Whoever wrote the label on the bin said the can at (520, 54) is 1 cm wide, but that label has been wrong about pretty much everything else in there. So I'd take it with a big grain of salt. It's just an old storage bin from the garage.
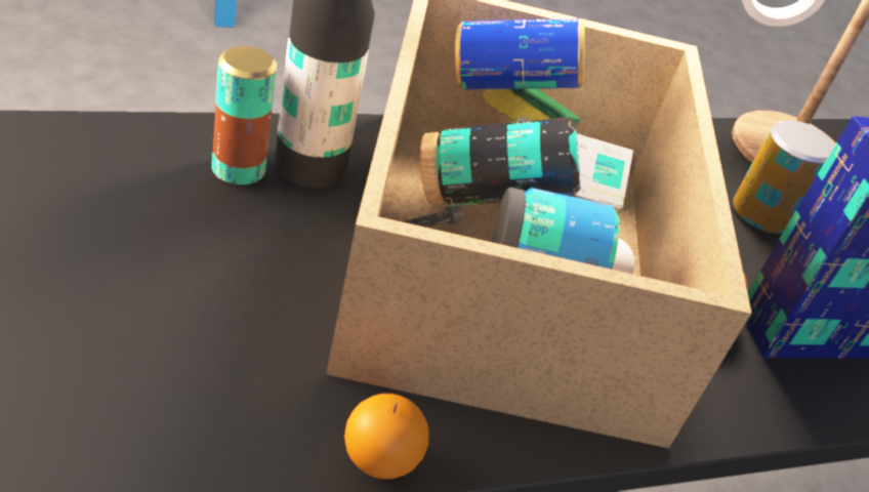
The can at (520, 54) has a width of 6.4 cm.
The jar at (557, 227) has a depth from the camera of 79.7 cm.
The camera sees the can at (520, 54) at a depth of 91.2 cm.
